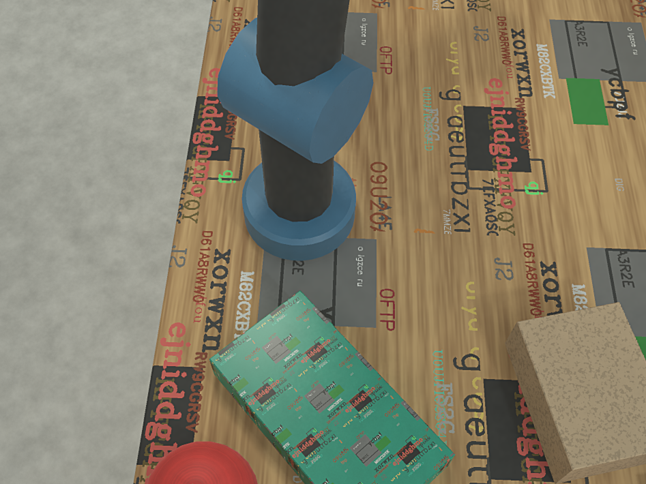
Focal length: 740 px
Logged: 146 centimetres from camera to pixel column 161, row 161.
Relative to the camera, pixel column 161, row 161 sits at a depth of 146 centimetres.
